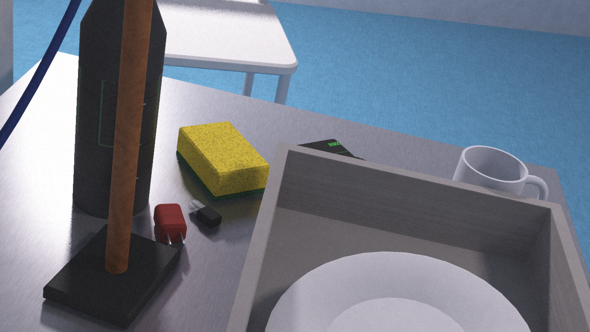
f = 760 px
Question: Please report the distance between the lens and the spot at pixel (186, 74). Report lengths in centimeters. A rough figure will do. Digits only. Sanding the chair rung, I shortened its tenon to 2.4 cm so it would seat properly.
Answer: 267

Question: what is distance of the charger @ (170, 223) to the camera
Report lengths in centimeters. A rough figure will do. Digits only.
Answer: 72

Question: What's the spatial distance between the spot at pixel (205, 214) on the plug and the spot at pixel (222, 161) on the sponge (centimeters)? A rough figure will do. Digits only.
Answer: 7

